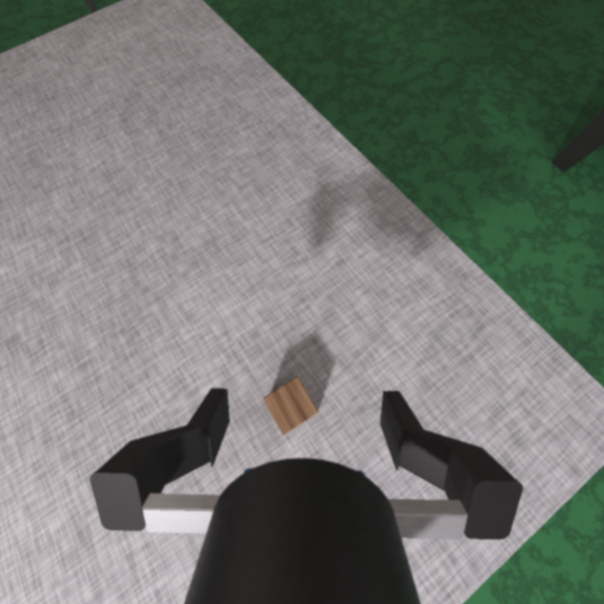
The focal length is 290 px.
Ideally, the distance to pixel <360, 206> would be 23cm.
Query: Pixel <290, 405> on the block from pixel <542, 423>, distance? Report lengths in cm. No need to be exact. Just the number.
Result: 22
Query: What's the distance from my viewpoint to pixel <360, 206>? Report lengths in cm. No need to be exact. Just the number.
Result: 32
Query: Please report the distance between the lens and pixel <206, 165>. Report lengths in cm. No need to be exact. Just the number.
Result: 35
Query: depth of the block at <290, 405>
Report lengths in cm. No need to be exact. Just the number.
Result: 23
